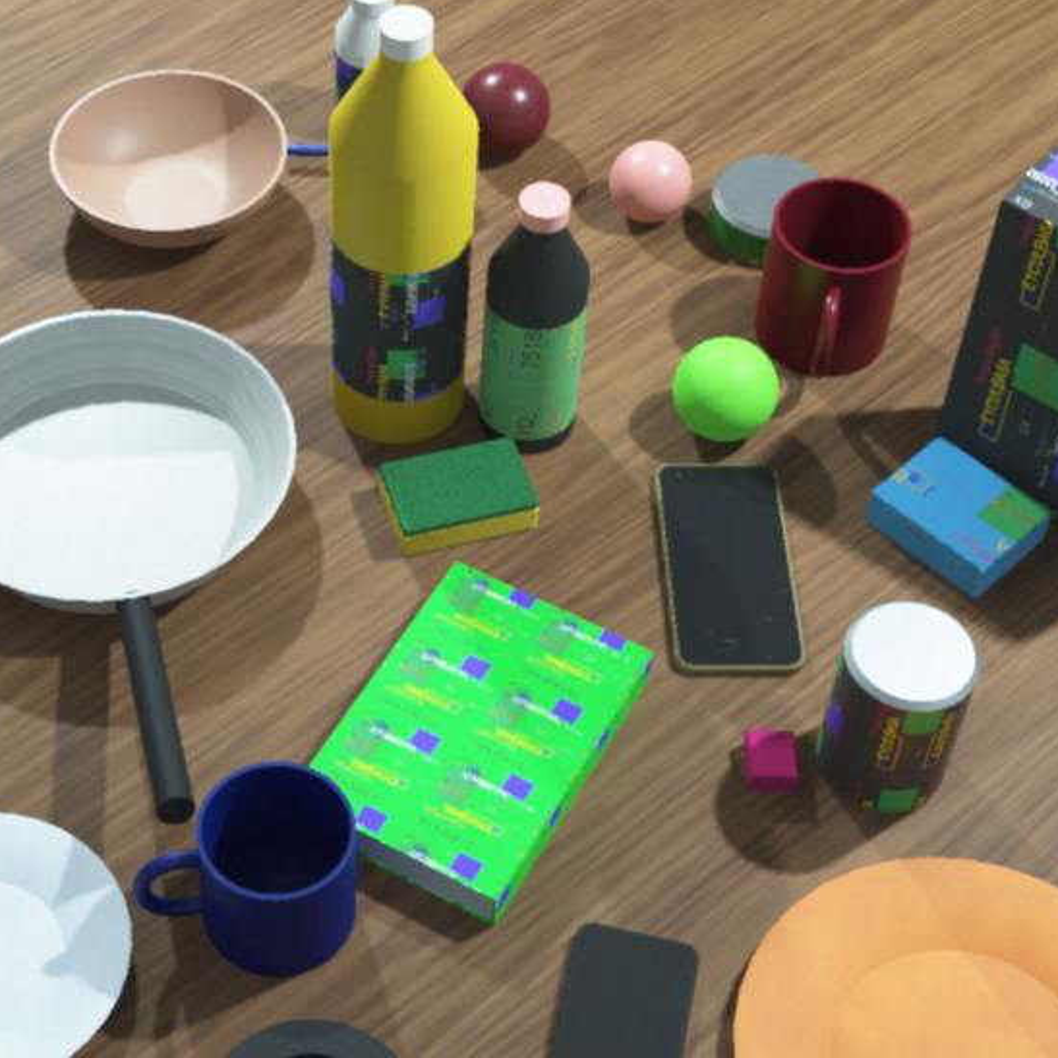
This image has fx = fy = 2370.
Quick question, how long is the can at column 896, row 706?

0.4 ft.

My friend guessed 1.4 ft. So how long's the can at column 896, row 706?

0.4 ft.

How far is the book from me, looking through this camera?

4.5 ft.

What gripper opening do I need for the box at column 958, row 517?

0.3 ft.

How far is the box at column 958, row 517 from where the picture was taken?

4.8 ft.

